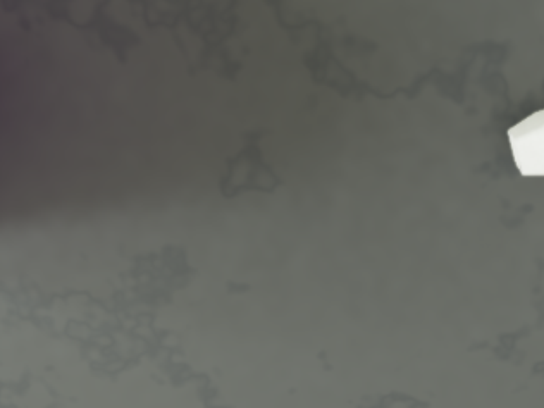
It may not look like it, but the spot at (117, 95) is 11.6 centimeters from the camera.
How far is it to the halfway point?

It works out to 5.8 centimeters.

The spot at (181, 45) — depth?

11.2 centimeters.

